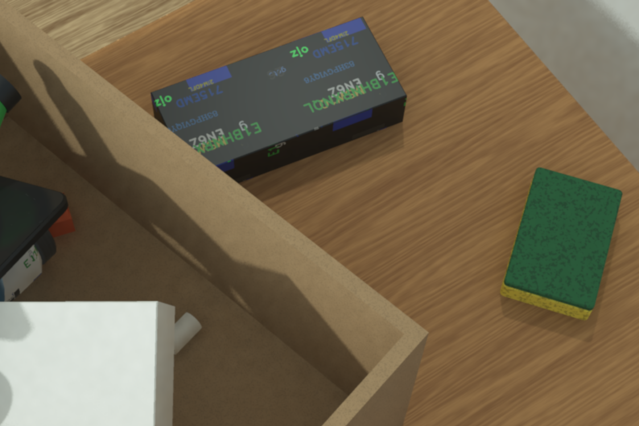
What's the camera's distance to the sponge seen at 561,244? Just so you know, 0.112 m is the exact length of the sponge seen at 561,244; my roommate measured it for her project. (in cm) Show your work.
True span ~ 11.2 cm (your figure)
Endpoints: (544, 308), (581, 179)
Span in the image = sqrt((581 - 544)**2 + (308 - 179)**2) = 134 px
Focal length ~ 1310 px
Distance = focal length * true span / span in the image = 1310 * 11.2 / 134 = 109.5 cm
